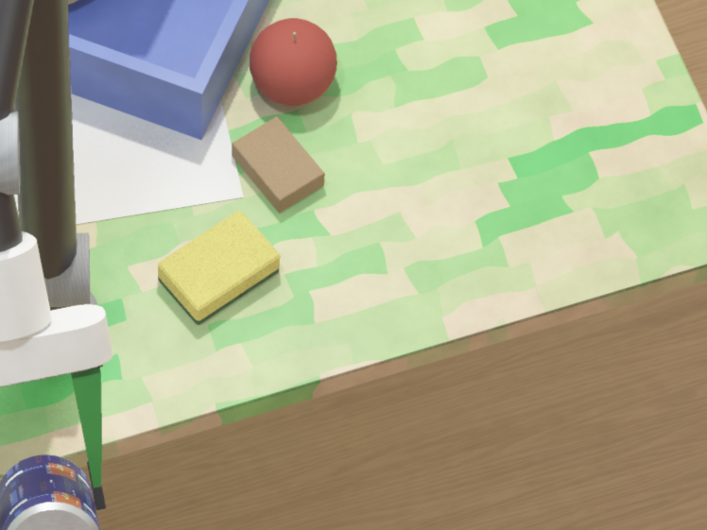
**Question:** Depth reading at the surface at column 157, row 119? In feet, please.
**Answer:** Roughly 11.2 feet.

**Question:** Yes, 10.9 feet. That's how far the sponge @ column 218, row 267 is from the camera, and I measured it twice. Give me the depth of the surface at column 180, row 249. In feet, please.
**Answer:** Roughly 10.9 feet.

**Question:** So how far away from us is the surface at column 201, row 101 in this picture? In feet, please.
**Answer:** Roughly 11 feet.

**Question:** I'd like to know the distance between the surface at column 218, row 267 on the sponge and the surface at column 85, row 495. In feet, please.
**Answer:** Roughly 1.5 feet.

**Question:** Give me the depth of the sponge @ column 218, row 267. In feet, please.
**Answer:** 10.9 feet.

